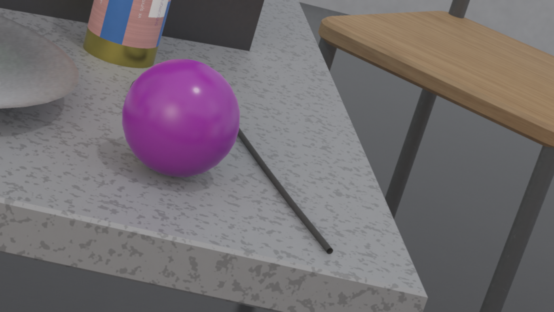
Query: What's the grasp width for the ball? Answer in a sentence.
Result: I'd estimate 6.5 cm.
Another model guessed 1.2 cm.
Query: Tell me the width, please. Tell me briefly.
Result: Looks like 6.5 cm.
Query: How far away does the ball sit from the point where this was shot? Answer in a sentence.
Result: The camera is 71 cm from the ball.
